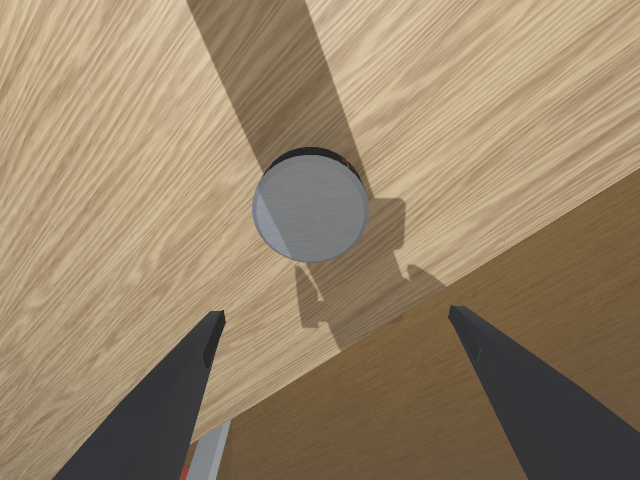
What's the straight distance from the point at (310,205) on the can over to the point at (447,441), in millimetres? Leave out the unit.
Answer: 2216
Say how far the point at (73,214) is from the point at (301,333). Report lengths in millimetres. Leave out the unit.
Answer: 235
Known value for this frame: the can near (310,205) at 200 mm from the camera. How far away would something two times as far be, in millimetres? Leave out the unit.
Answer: 400
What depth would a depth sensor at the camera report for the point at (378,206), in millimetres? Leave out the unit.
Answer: 238
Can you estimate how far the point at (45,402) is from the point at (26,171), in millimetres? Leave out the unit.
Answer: 324
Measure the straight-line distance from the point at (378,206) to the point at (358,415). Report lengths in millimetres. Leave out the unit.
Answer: 1760
